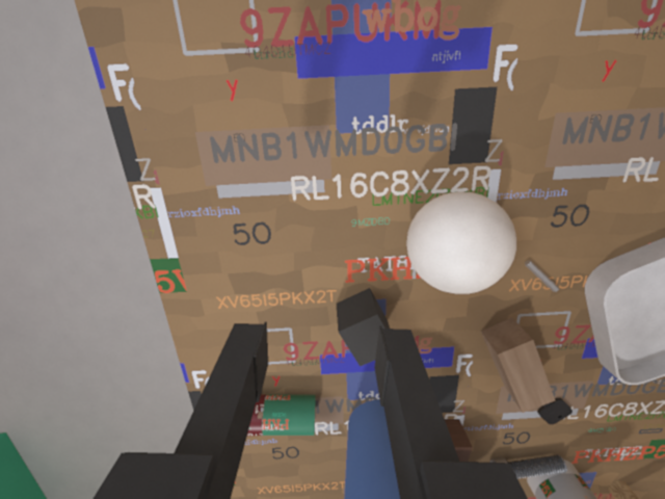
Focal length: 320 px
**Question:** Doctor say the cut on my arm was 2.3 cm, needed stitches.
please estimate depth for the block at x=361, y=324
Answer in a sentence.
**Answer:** The distance from the camera to the block at x=361, y=324 is 23.1 cm.

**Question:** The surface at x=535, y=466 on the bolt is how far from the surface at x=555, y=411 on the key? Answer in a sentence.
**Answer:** The distance from the surface at x=555, y=411 on the key to the surface at x=535, y=466 on the bolt is 6.5 cm.

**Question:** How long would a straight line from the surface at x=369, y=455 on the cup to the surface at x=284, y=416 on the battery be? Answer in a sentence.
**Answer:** The surface at x=369, y=455 on the cup and the surface at x=284, y=416 on the battery are 7.6 cm apart.

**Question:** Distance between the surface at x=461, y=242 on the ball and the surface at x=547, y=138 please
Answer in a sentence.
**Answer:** The segment joining the surface at x=461, y=242 on the ball and the surface at x=547, y=138 has a length of 11.2 cm.

